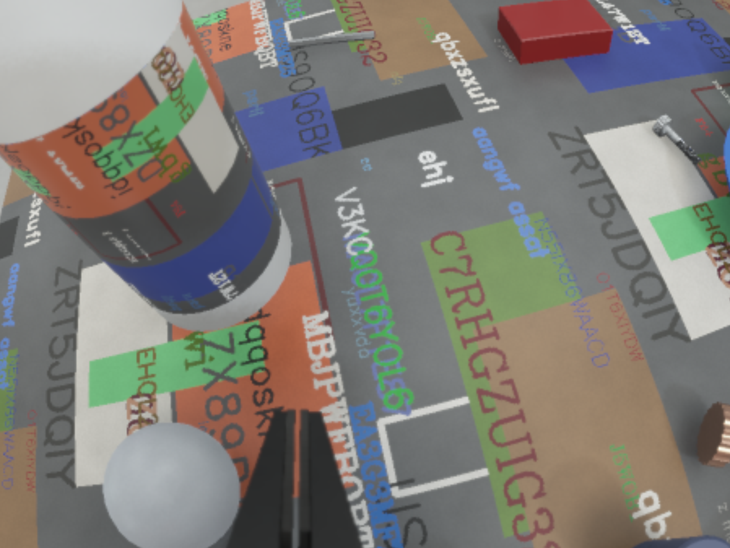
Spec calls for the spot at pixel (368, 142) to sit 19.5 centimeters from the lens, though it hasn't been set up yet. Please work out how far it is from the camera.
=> 21.5 centimeters
